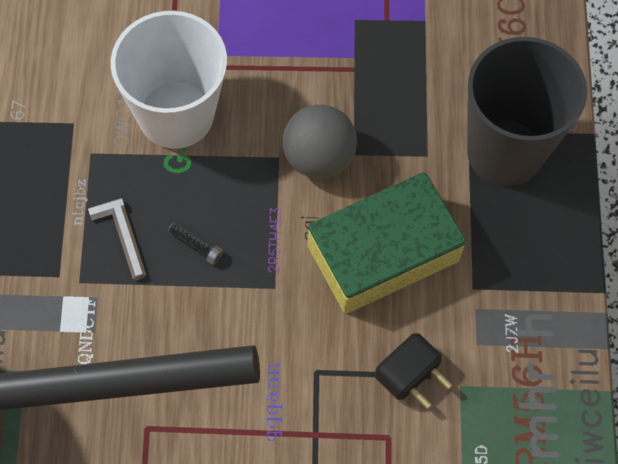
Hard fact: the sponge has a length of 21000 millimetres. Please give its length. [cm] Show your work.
21000 millimetres can't be right, so I'll go by the picture.
Depth ≈ 91.7 cm
Opposite edges: (321, 271), (449, 212)
Size in the image = √((449 - 321)² + (271 - 212)²) = 141 px
Focal length ≈ 1390 px
Physical size = depth × size in the image / focal length = 91.7 × 141 / 1390 = 9.3 cm
